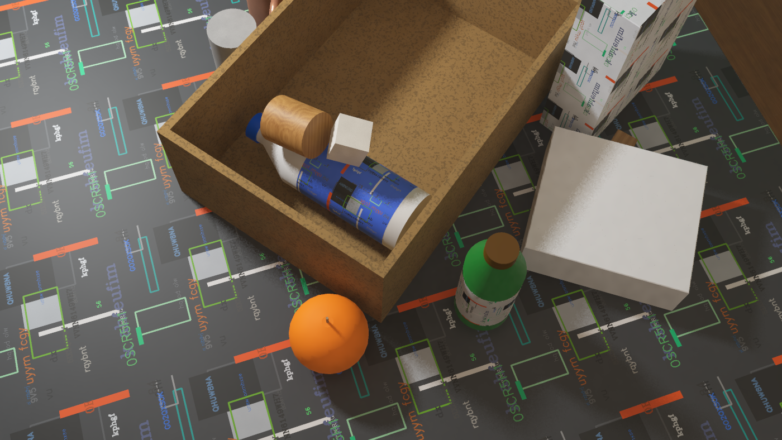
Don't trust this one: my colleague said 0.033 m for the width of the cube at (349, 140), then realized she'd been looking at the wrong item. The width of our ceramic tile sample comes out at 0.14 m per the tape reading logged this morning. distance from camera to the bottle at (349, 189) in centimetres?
That's 82.4 cm.
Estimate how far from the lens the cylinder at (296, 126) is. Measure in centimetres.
It's 79.1 cm away.
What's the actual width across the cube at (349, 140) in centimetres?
My estimate is 3.8 cm.
